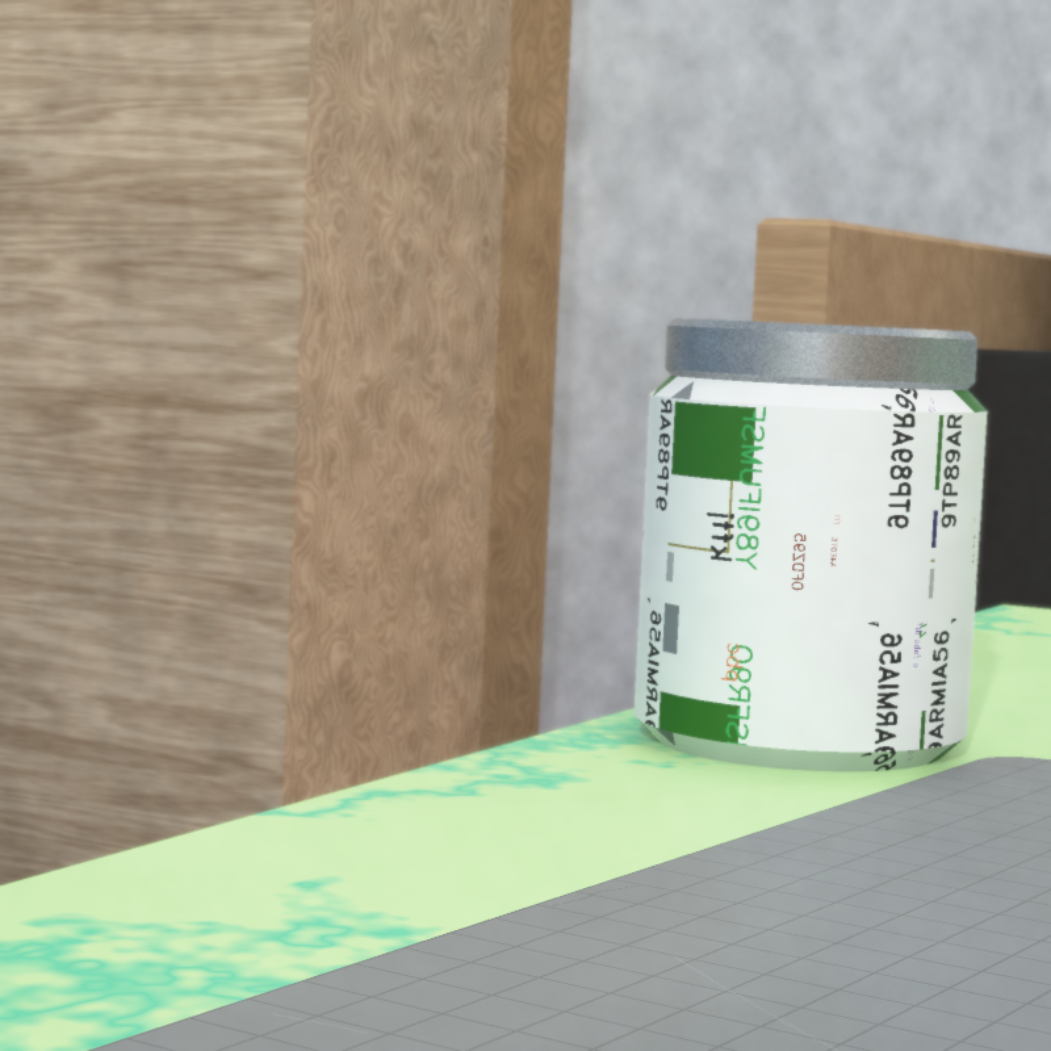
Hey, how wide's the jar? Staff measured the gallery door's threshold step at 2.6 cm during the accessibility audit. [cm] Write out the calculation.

Distance from the camera ≈ 61.0 cm
Endpoints: (642, 538), (978, 555)
Size in the image = sqrt((978 - 642)^2 + (555 - 538)^2) = 336 px
Focal length ≈ 2420 px
Real size = distance from the camera * size in the image / focal length = 61.0 * 336 / 2420 = 8.5 cm
